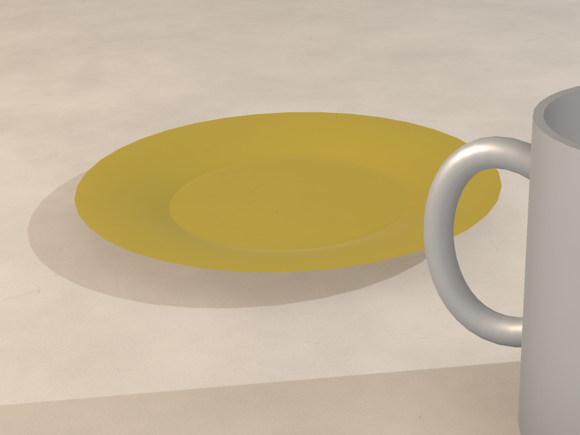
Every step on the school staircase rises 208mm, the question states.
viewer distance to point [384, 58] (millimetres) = 774
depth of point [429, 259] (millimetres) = 387
